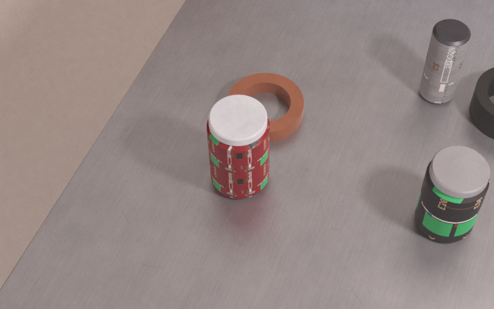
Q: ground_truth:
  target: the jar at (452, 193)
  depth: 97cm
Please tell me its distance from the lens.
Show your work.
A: Distance = 97.0 cm (as stated)
There's nothing to calculate: the depth is 97.0 cm.
